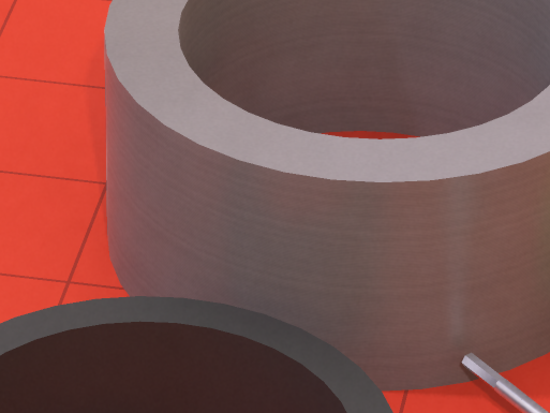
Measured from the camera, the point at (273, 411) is 27 inches away.
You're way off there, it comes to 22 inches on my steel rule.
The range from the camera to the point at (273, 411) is 22 inches.
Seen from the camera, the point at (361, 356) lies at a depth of 23 inches.
